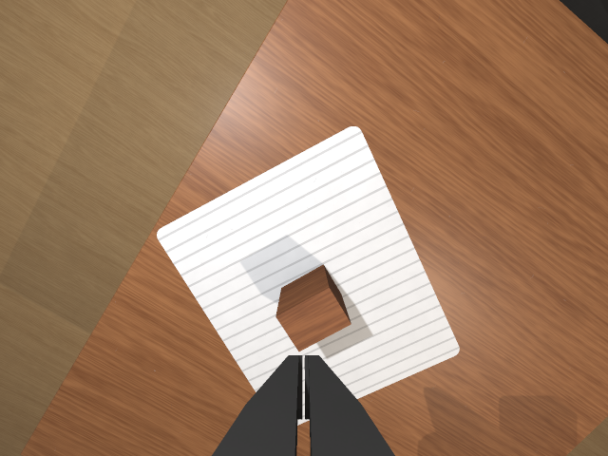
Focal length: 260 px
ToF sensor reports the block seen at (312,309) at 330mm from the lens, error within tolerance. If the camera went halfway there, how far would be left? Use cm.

16.5 cm

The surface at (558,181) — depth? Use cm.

39 cm

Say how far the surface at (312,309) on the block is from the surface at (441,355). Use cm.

27.2 cm

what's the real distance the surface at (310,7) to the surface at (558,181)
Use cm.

43.2 cm

